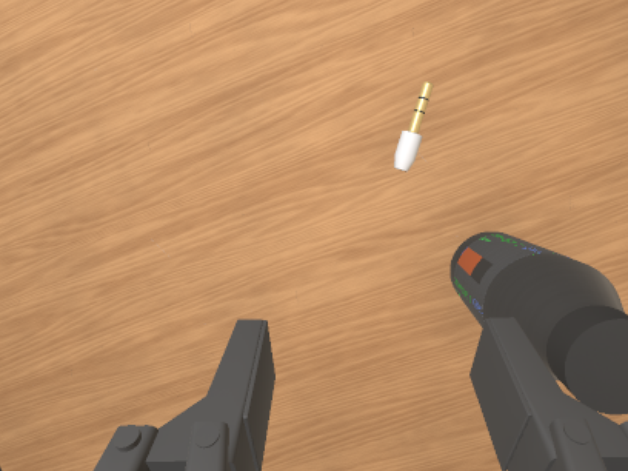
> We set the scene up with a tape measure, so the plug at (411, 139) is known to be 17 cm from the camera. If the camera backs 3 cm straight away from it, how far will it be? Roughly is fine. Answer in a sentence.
That would be 20 cm.
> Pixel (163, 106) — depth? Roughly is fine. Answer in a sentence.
The depth is 20 cm.
